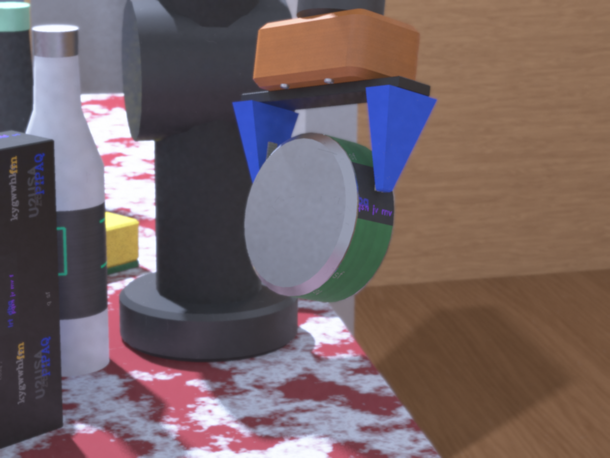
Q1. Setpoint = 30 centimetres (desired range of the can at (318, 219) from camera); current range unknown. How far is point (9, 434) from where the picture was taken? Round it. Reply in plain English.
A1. The camera is separated from point (9, 434) by 98 centimetres.

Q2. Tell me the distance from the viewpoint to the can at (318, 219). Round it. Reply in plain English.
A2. In camera coordinates, the can at (318, 219) has a depth of 82 centimetres.

